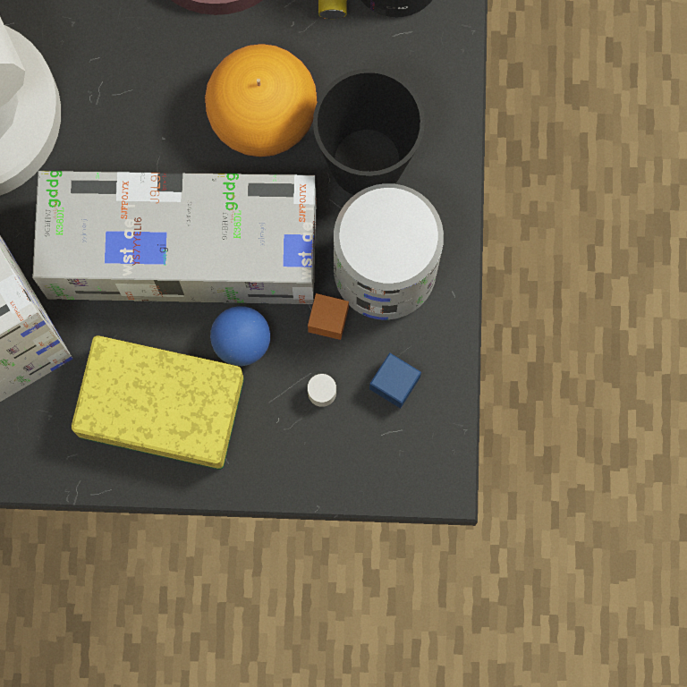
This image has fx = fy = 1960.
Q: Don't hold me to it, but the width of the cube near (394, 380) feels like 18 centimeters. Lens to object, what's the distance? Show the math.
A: Actual size: about 2.7 cm
Edges: (378, 370), (411, 390)
Apparent size = sqrt((411 - 378)^2 + (390 - 370)^2) = 39 px
Depth = focal length * actual size / apparent size = 1960 * 2.7 / 39 = 135.7 cm
